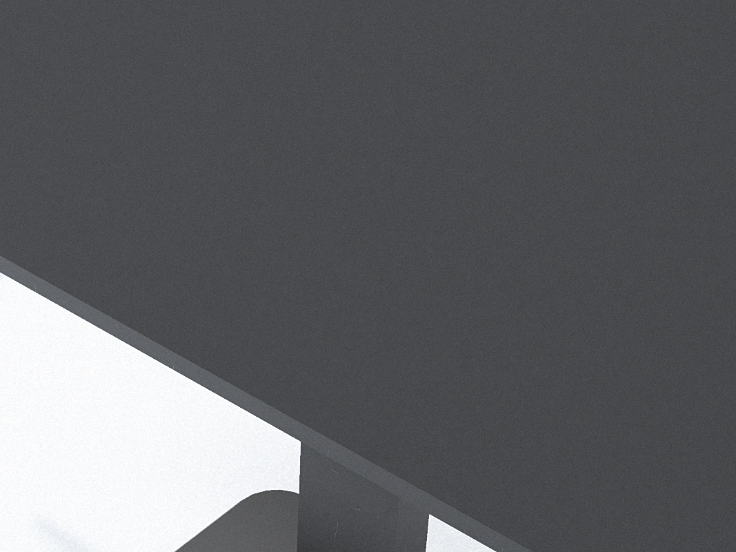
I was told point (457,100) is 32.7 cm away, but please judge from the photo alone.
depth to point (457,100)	61.4 cm
